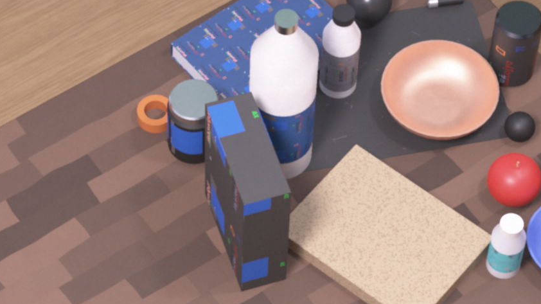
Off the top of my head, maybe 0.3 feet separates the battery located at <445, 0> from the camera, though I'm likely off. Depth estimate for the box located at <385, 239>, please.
9.9 feet
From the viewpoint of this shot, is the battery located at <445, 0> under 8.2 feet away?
No
